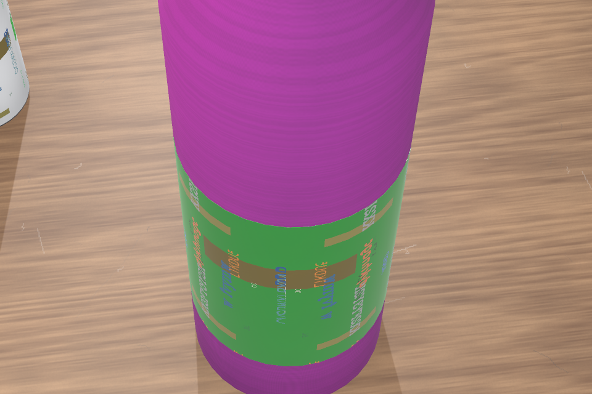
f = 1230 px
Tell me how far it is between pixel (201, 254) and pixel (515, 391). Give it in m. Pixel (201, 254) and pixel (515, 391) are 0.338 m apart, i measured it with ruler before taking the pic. 0.338 m
